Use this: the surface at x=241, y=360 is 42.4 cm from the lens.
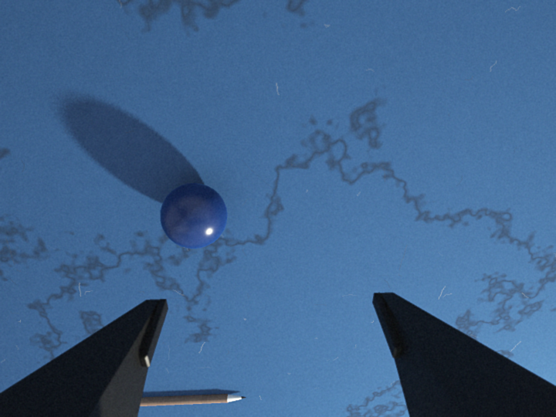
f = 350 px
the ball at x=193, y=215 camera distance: 27.1 cm
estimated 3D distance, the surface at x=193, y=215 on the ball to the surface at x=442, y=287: 28.5 cm
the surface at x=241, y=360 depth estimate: 42.4 cm
